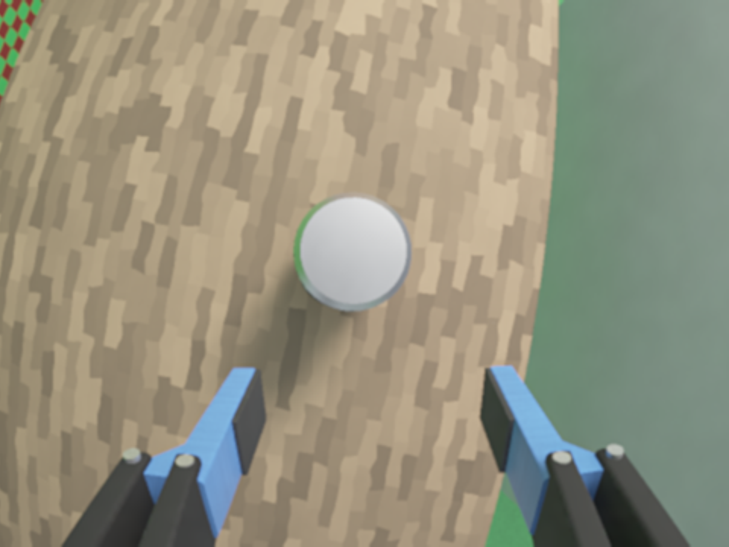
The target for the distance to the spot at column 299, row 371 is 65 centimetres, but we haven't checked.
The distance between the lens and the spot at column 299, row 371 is 36 centimetres.
